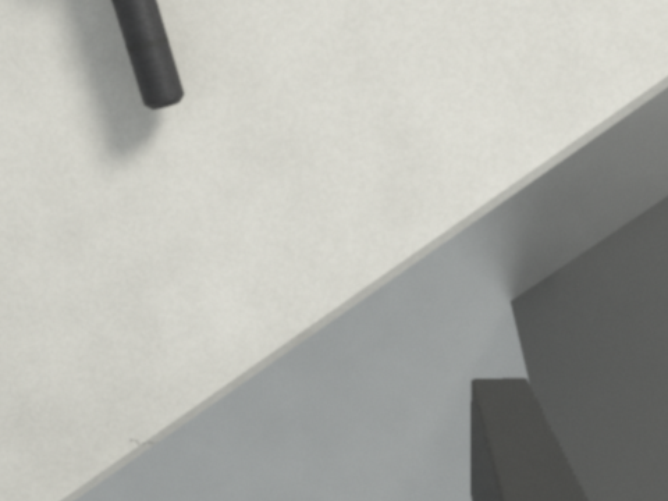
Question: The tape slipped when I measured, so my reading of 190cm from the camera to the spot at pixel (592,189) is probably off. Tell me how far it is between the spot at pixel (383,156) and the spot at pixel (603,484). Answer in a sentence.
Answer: Measured point to point, the spot at pixel (383,156) and the spot at pixel (603,484) are 53cm apart.

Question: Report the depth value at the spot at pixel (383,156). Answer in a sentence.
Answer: The z-distance from the camera to the spot at pixel (383,156) is 16cm.

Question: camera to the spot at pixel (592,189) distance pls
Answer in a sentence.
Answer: The camera is separated from the spot at pixel (592,189) by 97cm.

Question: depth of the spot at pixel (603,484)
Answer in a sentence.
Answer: In camera coordinates, the spot at pixel (603,484) has a depth of 65cm.

